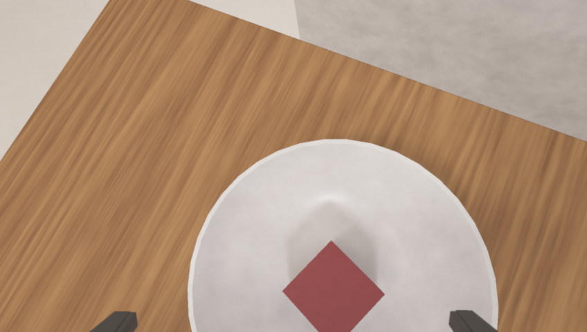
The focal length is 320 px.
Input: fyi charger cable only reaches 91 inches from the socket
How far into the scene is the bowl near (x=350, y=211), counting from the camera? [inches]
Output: Looks like 9.8 inches.
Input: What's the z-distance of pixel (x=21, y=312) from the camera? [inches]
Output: Approximately 10.4 inches.
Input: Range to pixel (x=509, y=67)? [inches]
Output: Its depth is about 26.1 inches.
